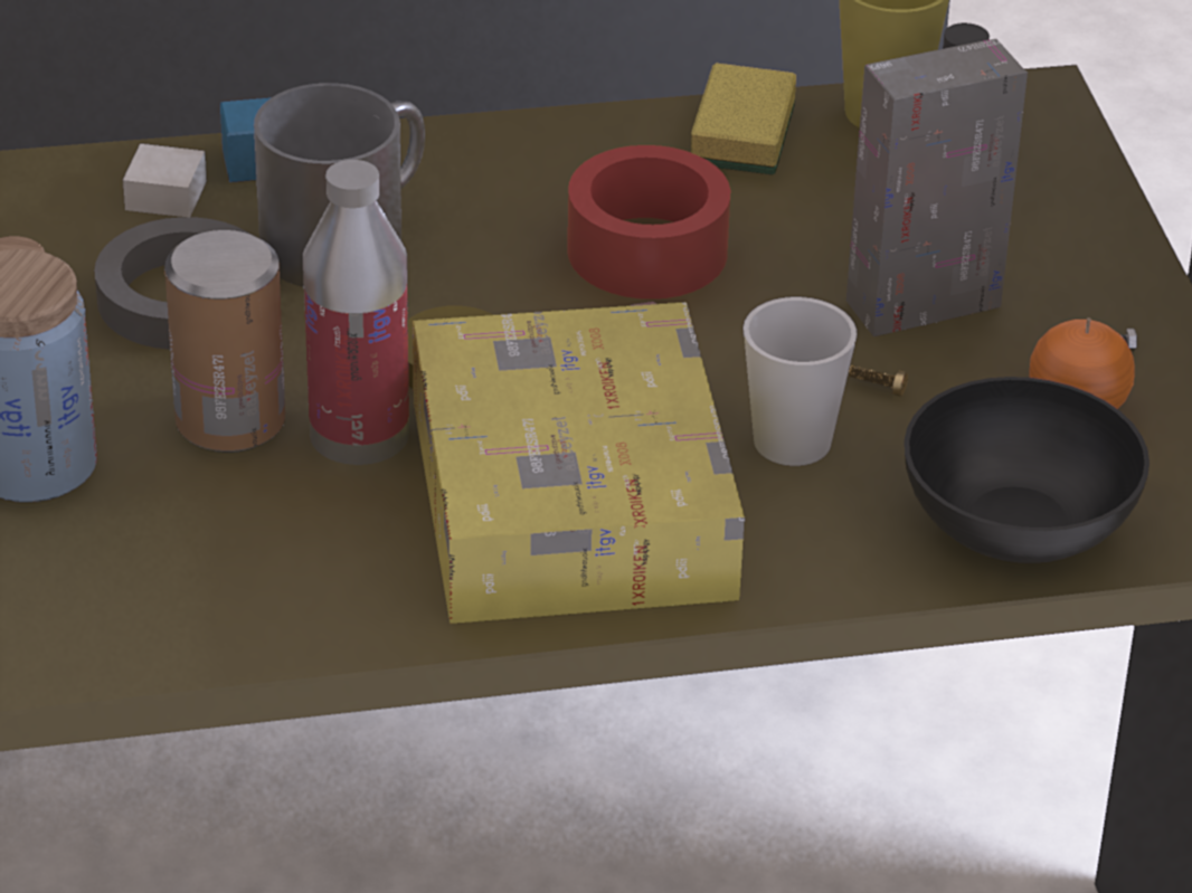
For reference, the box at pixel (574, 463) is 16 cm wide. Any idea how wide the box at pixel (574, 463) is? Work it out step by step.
Physical size ≈ 16.0 cm, as given
There's nothing to calculate: the width is 16.0 cm.
